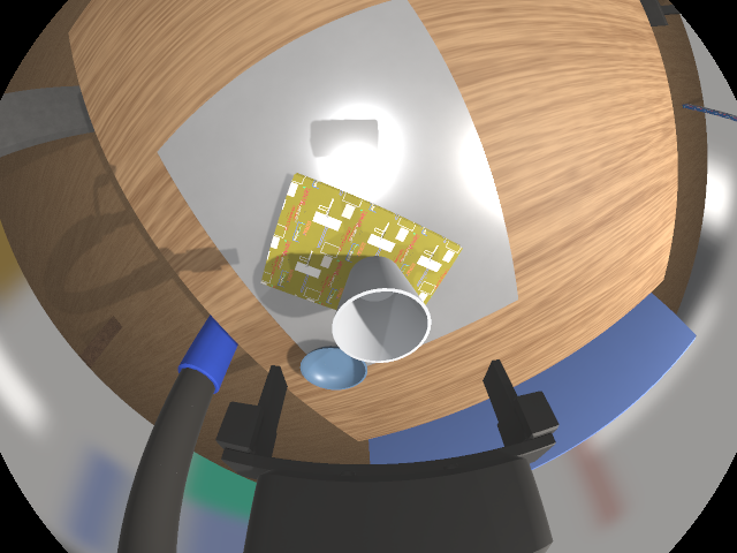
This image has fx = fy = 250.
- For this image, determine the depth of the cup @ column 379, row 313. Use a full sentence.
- The z-distance from the camera to the cup @ column 379, row 313 is 0.285 metres.
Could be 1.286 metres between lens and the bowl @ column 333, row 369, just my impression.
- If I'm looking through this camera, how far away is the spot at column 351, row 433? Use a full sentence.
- Along the camera's viewing axis, the spot at column 351, row 433 is 0.507 metres out.
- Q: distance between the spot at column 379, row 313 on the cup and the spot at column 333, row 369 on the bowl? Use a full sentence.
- Between the spot at column 379, row 313 on the cup and the spot at column 333, row 369 on the bowl, the distance is 0.151 metres.
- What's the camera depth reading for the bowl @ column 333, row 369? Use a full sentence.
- The bowl @ column 333, row 369 has a depth from the camera of 0.375 metres.
